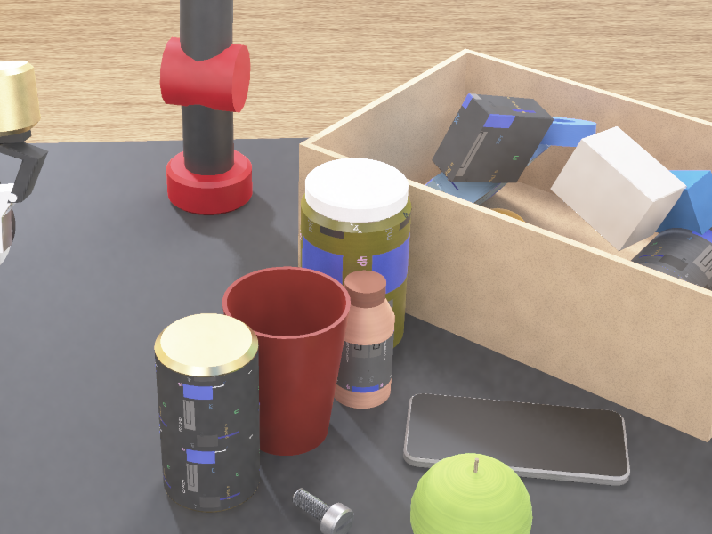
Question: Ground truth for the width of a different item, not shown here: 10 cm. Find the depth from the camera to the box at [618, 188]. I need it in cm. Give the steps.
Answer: Real span ~ 9.1 cm
Opposite edges: (574, 151), (659, 224)
Span in pixels = sqrt((659 - 574)**2 + (224 - 151)**2) = 112 px
Focal length ~ 1270 px
Distance = focal length * real span / span in pixels = 1270 * 9.1 / 112 = 103.2 cm
